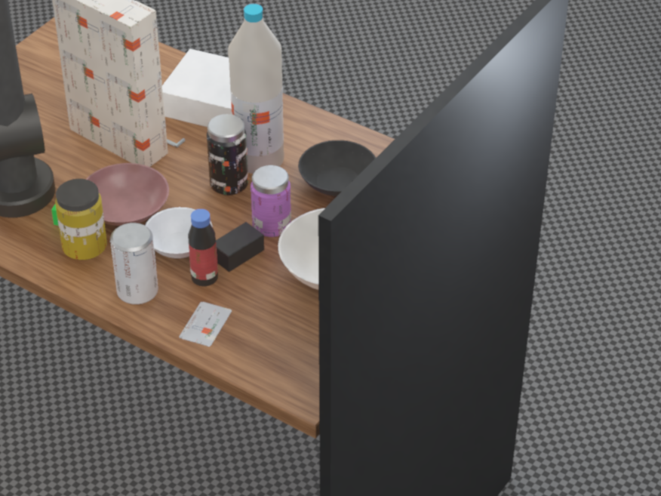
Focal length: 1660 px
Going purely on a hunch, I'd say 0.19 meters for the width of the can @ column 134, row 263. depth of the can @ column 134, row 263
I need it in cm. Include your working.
True size ≈ 6.3 cm
Edges: (114, 266), (154, 261)
Size in pixels = √((154 - 114)² + (266 - 261)²) = 40 px
Depth = focal length × true size / size in pixels = 1660 × 6.3 / 40 = 261.4 cm
